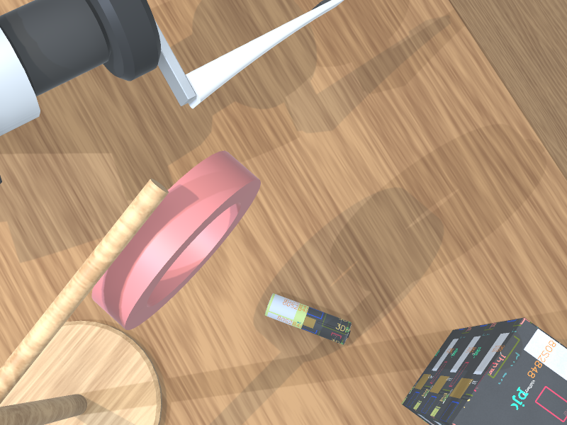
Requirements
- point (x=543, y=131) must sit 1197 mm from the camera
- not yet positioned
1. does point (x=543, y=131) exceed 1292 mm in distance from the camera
yes
